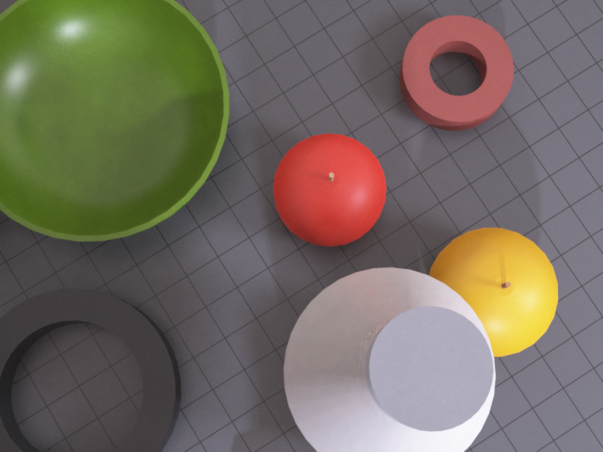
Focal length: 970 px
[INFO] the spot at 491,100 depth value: 0.535 m
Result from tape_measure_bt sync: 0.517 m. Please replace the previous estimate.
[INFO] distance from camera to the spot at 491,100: 0.517 m
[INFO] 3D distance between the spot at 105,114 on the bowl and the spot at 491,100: 0.209 m
